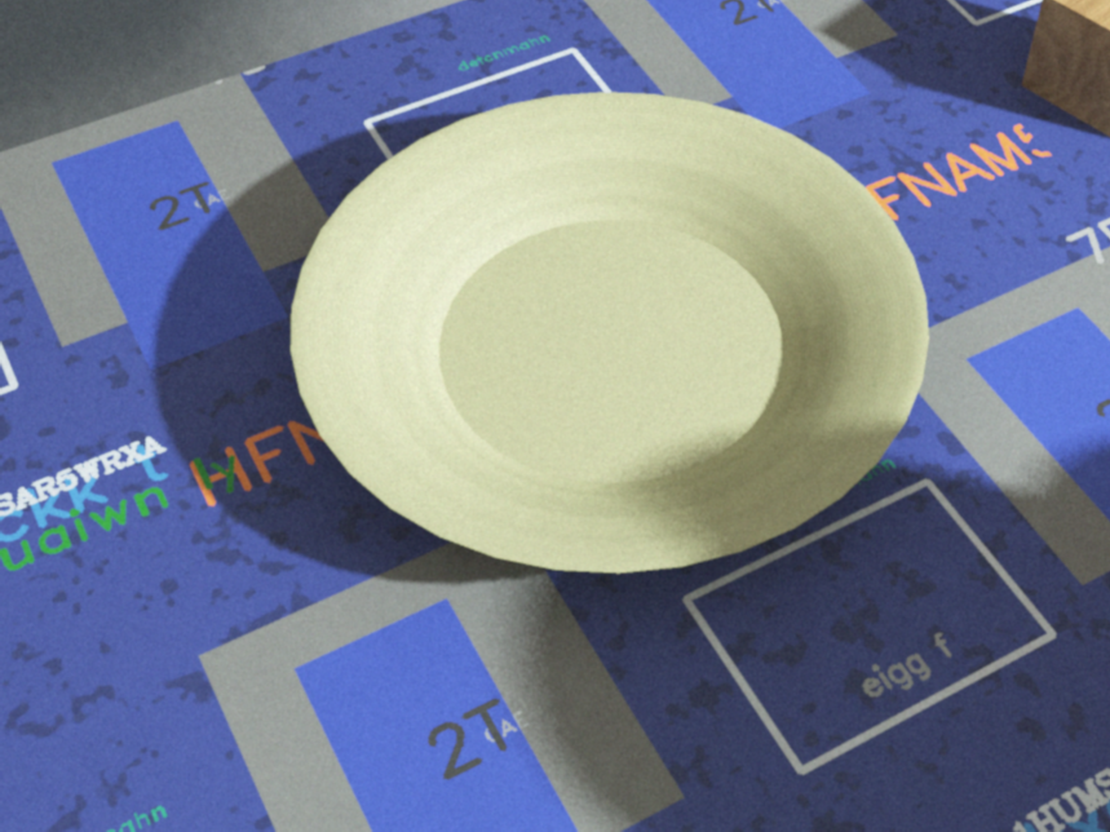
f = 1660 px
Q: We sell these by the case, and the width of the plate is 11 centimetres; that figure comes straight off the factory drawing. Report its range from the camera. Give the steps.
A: True size = 11.0 cm (your figure)
Endpoints: (293, 317), (927, 346)
Size in pixels = sqrt((927 - 293)^2 + (346 - 317)^2) = 635 px
Depth = focal length * true size / size in pixels = 1660 * 11.0 / 635 = 28.8 cm
